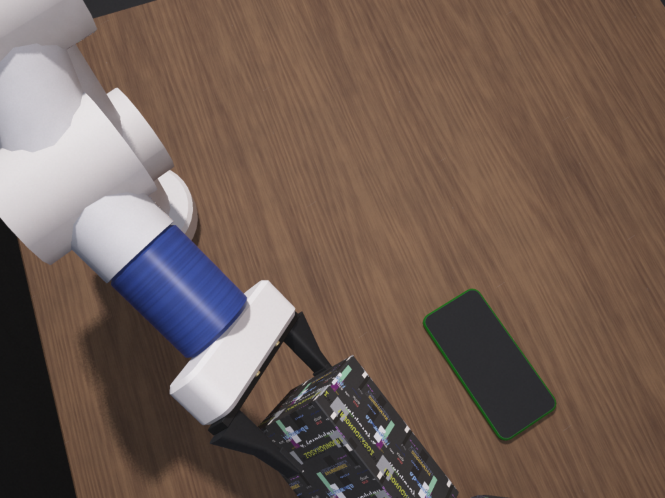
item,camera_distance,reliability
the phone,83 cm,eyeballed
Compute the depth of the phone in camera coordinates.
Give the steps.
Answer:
Real size ≈ 6.8 cm
Edge pixels: (460, 382), (516, 345)
Size in the image = √((516 - 460)² + (382 - 345)²) = 67 px
Focal length ≈ 660 px
Distance = focal length · real size / size in the image = 660 · 6.8 / 67 = 67.0 cm
